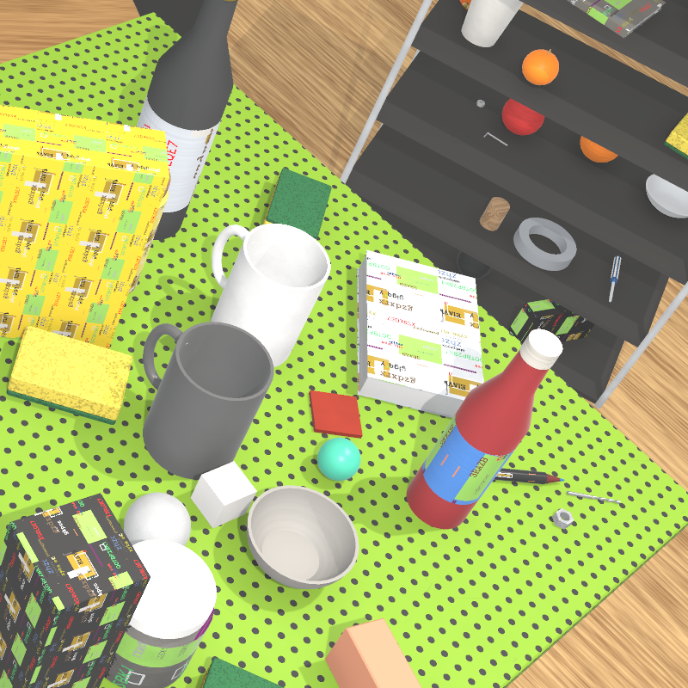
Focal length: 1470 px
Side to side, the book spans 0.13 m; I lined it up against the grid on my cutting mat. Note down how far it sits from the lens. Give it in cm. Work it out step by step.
True size: about 13.0 cm, as given
Edges: (357, 334), (479, 334)
Apparent size = 479 - 357 = 122 px
Distance from the camera = focal length * true size / apparent size = 1470 * 13.0 / 122 = 156.6 cm
